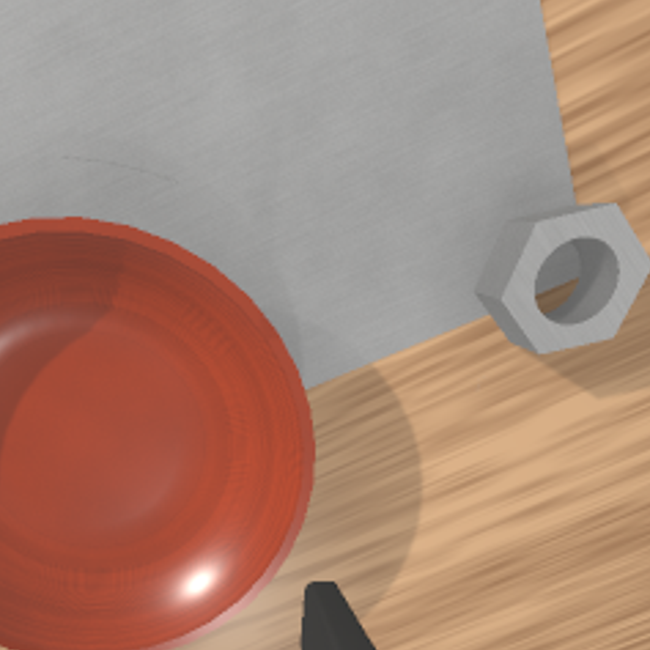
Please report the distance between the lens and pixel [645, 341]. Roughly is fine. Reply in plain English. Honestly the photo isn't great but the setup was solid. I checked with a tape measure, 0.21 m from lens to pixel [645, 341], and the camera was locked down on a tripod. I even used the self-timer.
The depth is 0.21 m.

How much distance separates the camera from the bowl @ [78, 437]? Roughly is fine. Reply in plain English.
0.18 m from the camera.

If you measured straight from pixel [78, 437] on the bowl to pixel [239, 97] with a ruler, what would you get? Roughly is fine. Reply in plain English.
I get 0.1 m.

